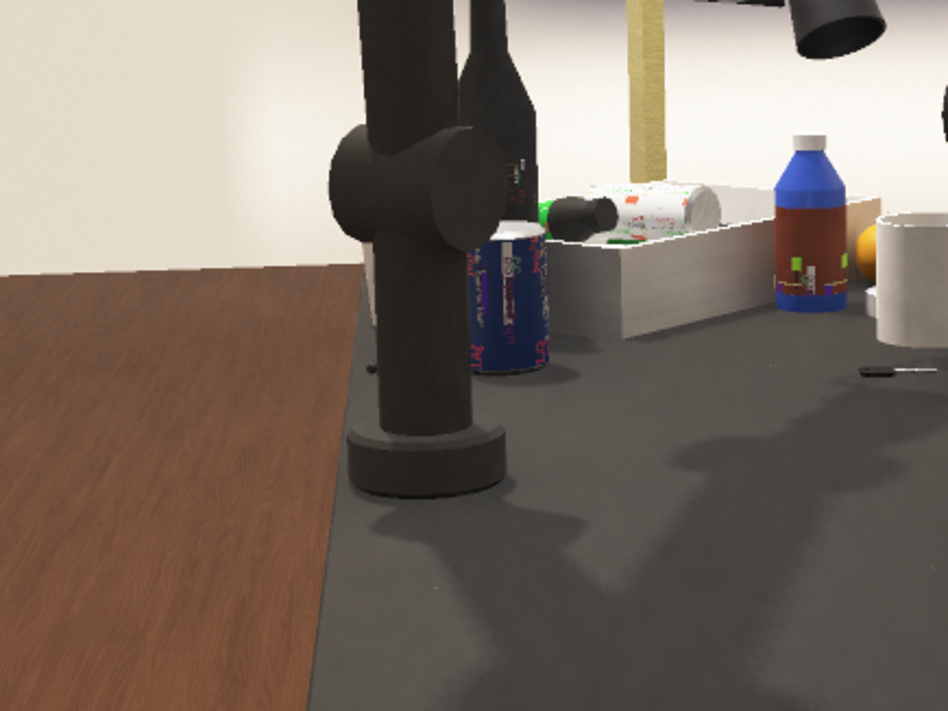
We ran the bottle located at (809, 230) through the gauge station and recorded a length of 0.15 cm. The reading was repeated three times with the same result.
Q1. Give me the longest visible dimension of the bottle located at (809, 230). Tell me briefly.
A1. I think there's been a mix-up: it looks like 0.15 m, not 0.15 cm.

